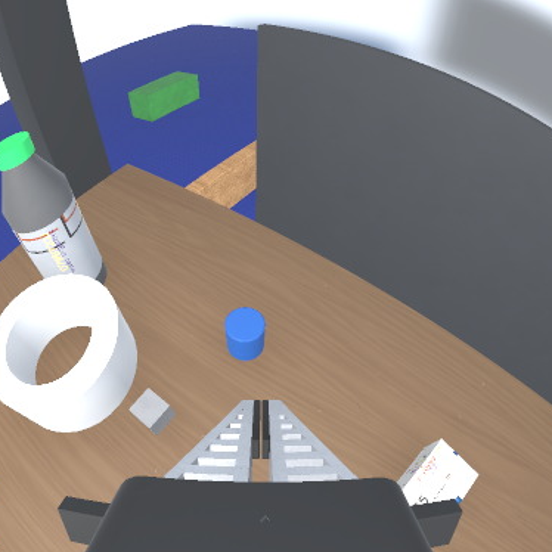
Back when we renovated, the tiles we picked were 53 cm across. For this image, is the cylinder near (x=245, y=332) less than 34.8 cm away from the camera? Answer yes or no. yes
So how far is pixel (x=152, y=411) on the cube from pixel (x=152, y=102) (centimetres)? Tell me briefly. About 250.5 cm, straight-line.
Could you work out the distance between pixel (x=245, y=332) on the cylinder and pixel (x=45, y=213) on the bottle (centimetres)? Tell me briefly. Just about 17 cm.
